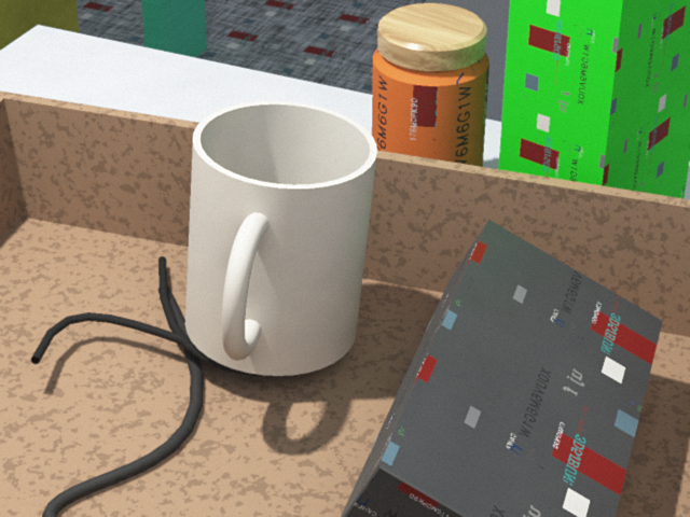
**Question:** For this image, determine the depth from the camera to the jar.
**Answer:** about 0.778 m

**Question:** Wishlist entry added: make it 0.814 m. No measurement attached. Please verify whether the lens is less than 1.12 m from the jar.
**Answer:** yep

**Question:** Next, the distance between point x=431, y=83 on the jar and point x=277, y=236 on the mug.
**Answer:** about 0.16 m

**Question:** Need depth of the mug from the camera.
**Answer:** about 0.66 m

